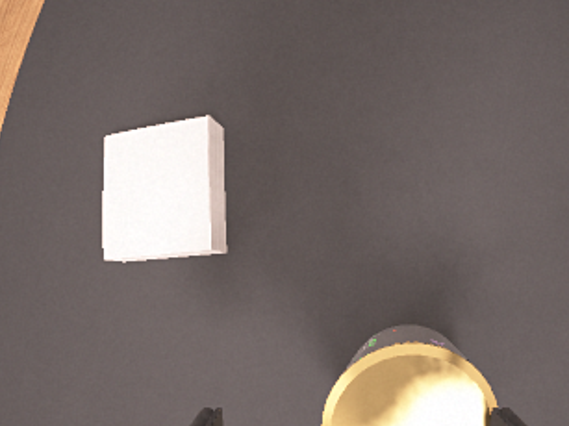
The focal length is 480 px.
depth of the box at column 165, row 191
around 0.304m

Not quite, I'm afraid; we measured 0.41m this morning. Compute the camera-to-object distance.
0.41m

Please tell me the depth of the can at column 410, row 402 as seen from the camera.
around 0.235m

